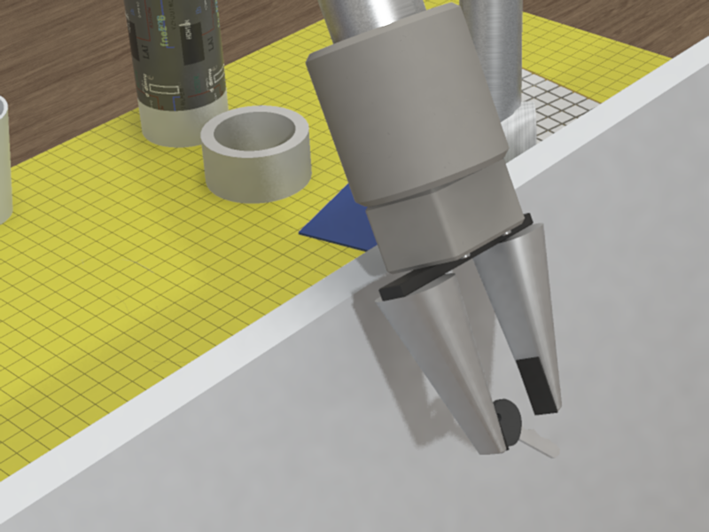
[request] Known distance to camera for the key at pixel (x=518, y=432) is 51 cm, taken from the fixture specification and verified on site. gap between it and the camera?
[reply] That's given as 51 cm.
